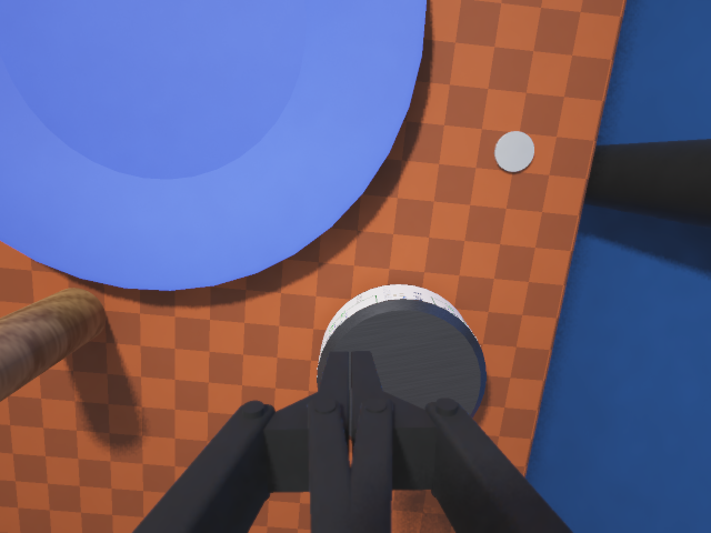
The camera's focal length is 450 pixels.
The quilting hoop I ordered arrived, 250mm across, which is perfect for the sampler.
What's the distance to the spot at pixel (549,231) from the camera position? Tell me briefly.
Depth: 238mm.
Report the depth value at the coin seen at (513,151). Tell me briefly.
It's roughly 226mm from the lens.
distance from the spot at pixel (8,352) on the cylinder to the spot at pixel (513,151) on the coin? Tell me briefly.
Roughly 243mm.
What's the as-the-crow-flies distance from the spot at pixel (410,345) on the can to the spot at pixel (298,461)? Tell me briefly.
Close to 127mm.
